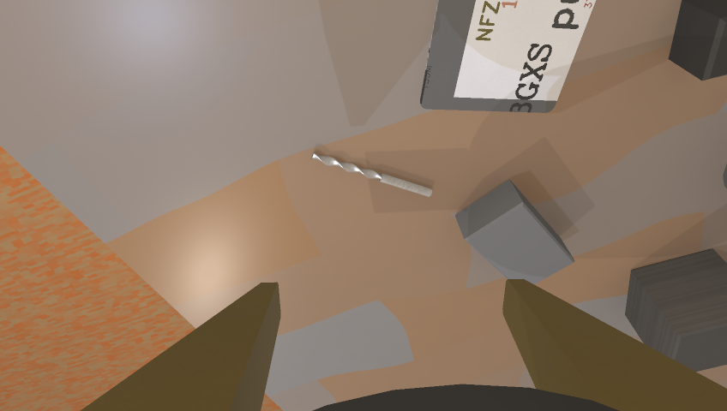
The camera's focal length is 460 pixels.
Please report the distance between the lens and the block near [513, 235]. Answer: Roughly 19.9 cm
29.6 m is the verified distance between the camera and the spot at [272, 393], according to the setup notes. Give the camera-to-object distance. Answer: Roughly 29.6 cm. The 29.6 m figure must have the wrong number or unit.
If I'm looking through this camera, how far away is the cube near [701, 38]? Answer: Roughly 15.1 cm
